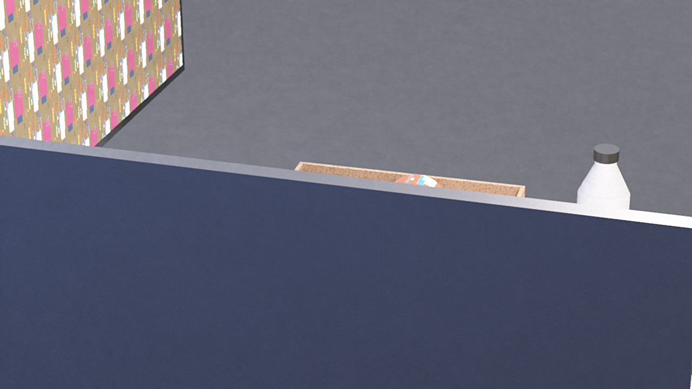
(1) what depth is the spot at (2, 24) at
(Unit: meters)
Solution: 1.99 m
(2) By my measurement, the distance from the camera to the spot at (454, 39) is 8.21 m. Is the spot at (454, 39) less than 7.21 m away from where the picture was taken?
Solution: nope
